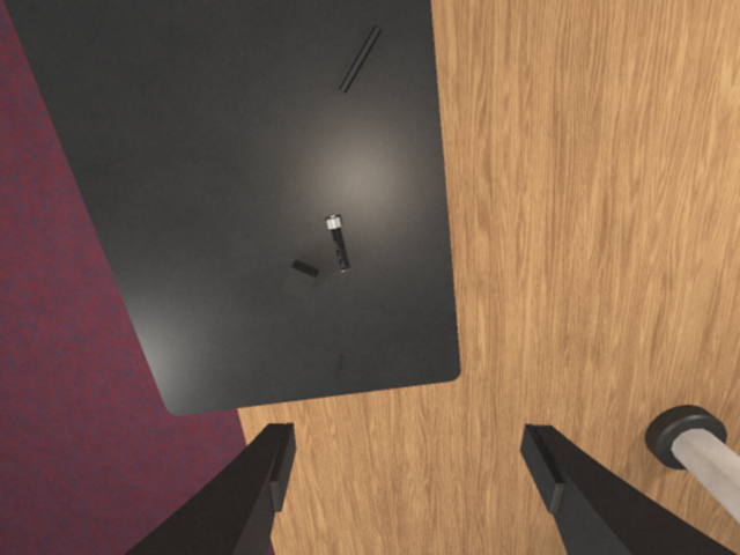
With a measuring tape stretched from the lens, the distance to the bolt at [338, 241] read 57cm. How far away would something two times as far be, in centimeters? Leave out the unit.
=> 114
